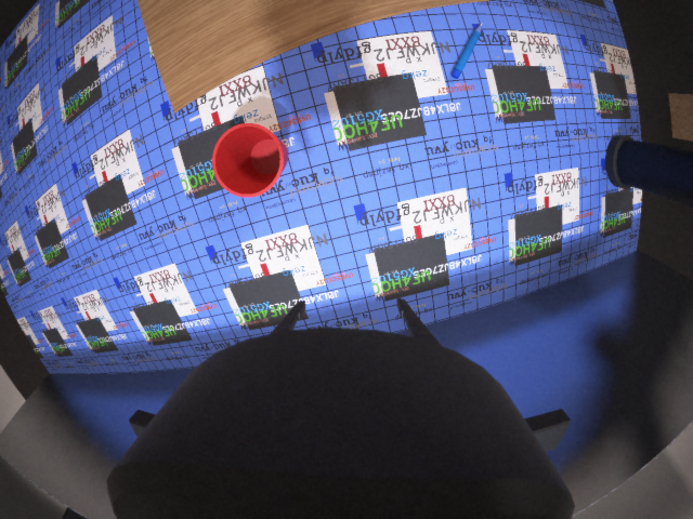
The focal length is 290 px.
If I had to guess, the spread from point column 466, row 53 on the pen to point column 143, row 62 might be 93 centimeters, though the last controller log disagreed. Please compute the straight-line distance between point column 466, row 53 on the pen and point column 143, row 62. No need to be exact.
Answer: 41 centimeters
